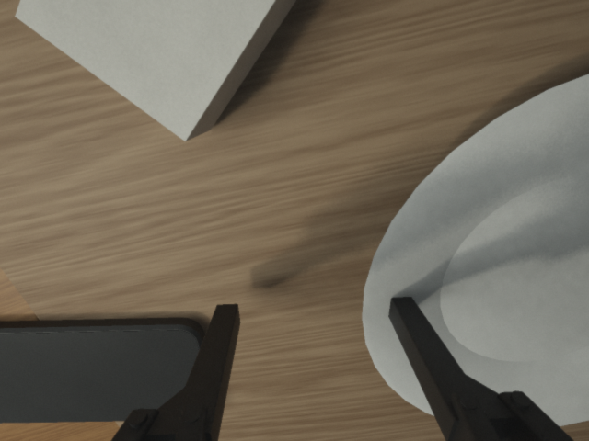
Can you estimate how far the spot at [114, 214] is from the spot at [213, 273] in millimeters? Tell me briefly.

Around 50mm.

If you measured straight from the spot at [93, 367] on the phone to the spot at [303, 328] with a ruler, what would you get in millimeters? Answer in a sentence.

I get 113mm.

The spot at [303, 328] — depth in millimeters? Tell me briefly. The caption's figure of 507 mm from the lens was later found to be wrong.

153mm.

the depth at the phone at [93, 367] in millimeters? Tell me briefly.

154mm, roughly.

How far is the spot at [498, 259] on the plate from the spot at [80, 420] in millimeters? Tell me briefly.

245mm or so.

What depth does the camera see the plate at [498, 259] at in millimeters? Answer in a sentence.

It's about 131mm away.

